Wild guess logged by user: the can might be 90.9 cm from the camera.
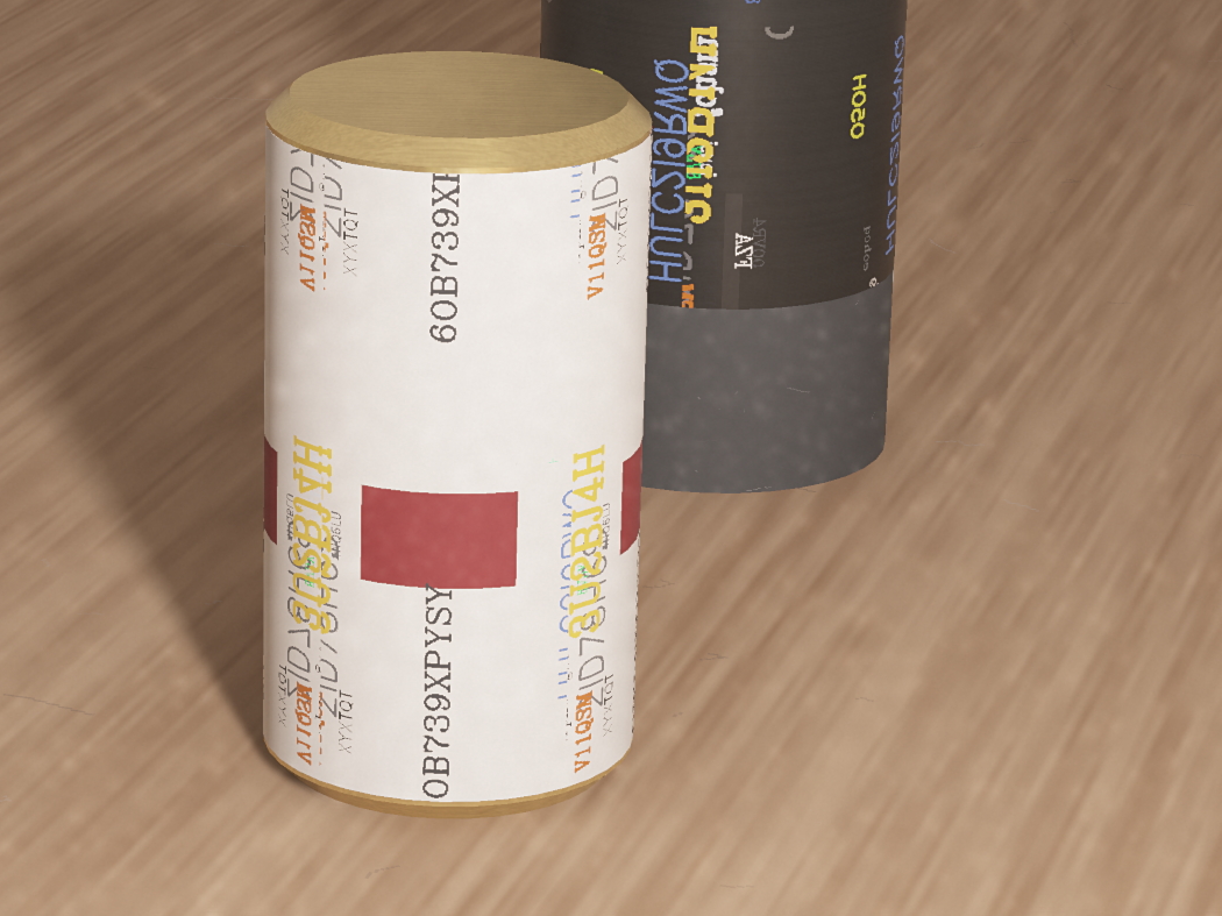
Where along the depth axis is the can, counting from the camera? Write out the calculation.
True size ~ 13.3 cm
Edge pixels: (454, 817), (459, 51)
Apparent size = sqrt((459 - 454)**2 + (817 - 51)**2) = 766 px
Focal length ~ 4740 px
Distance = focal length * true size / apparent size = 4740 * 13.3 / 766 = 82.3 cm
